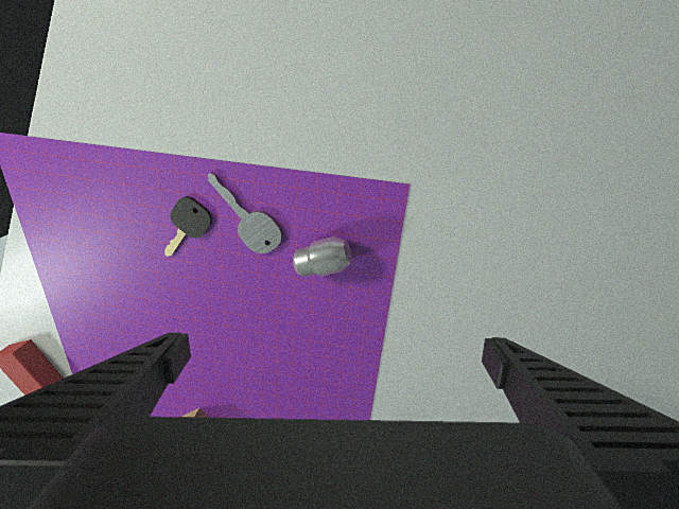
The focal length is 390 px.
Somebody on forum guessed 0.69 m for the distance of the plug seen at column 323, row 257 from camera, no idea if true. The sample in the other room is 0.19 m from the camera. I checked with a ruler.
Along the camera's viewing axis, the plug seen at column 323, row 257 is 0.229 m out.
